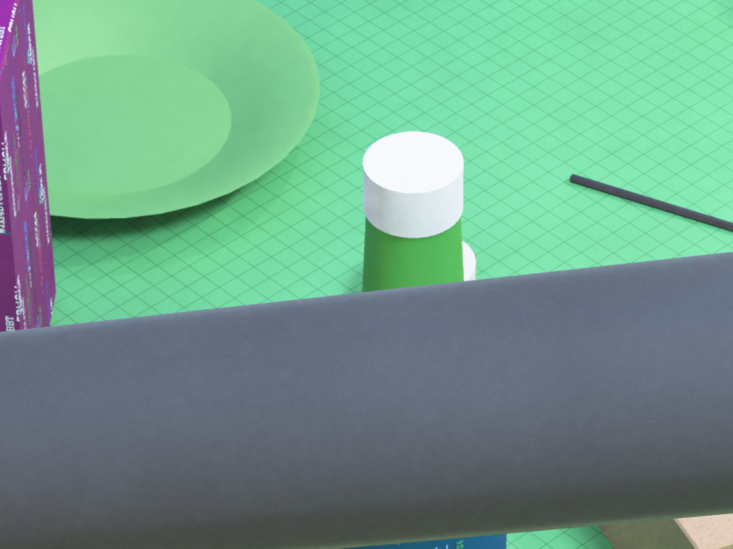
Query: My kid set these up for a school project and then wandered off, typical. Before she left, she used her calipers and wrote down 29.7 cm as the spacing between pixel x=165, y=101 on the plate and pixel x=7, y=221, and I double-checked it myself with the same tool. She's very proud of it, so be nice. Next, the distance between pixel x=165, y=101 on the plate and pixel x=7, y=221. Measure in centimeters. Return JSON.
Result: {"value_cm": 29.7}
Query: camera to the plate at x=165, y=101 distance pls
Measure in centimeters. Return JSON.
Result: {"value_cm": 200.6}
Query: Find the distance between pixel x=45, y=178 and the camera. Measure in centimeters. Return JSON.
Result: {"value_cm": 184}
